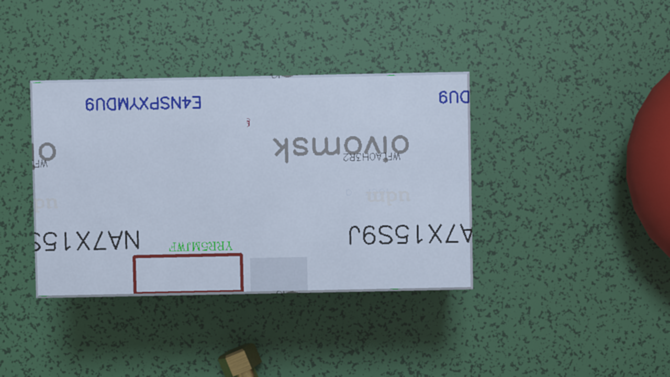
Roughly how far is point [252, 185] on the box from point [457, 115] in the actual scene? 2.6 inches
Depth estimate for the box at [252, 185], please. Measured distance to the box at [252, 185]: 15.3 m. About 15.3 inches, going by the photo. Is 15.3 m a typo?
